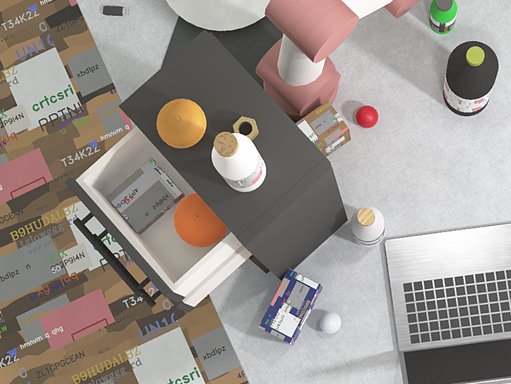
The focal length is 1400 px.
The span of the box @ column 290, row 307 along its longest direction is 0.12 metres.
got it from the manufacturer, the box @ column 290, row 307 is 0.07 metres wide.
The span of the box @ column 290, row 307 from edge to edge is 0.07 metres.
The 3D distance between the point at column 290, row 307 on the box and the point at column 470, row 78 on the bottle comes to 0.54 metres.
